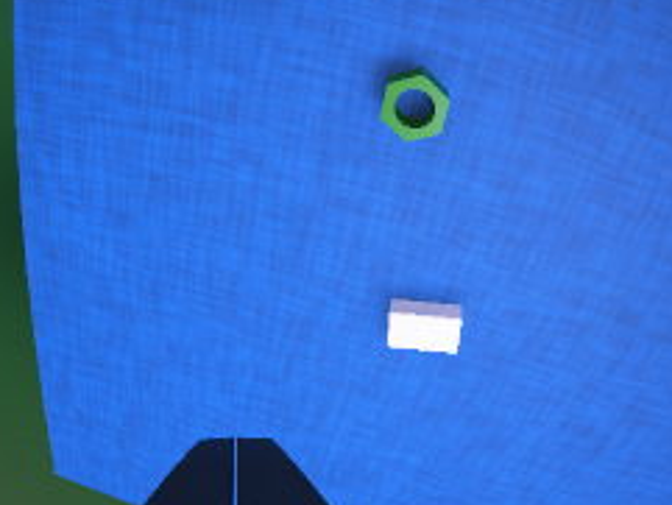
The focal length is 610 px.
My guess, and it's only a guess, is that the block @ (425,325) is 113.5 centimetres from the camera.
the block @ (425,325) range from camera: 36.7 centimetres
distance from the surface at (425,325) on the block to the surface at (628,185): 14.7 centimetres
